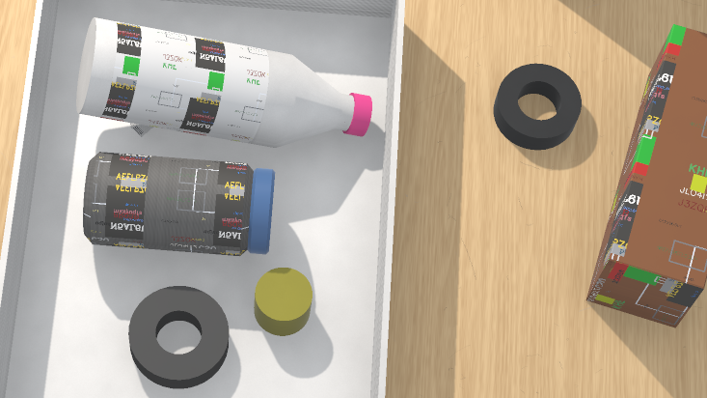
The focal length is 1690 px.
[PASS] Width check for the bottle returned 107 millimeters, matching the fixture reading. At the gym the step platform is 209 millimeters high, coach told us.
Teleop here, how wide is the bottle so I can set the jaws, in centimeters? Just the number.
10.7

